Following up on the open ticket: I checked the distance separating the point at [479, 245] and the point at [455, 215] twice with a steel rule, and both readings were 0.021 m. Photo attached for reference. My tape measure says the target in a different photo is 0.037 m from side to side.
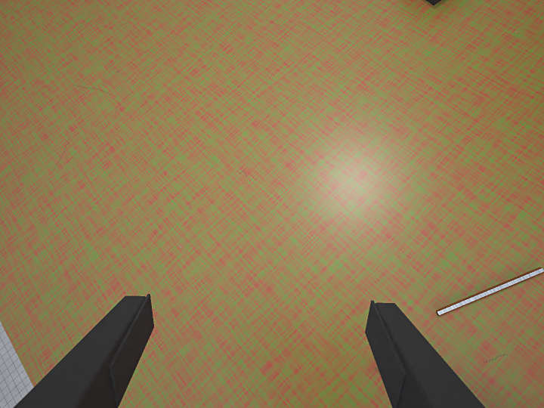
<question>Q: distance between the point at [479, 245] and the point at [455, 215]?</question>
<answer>No need to estimate: it's 0.021 m.</answer>
